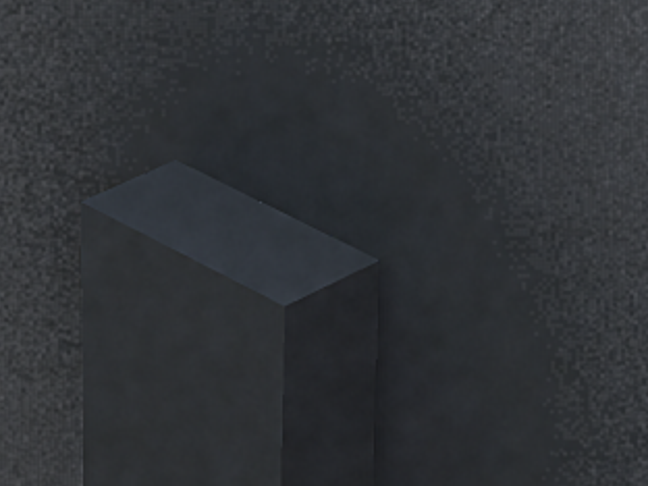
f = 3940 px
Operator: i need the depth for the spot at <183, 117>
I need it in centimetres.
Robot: around 76.2 centimetres
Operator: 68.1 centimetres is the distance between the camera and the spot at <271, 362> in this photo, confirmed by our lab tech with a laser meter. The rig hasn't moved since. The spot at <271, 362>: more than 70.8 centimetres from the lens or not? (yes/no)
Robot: no
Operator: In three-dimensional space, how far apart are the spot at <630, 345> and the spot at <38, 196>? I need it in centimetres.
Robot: around 15 centimetres
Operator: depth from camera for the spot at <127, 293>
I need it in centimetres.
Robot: around 70.4 centimetres
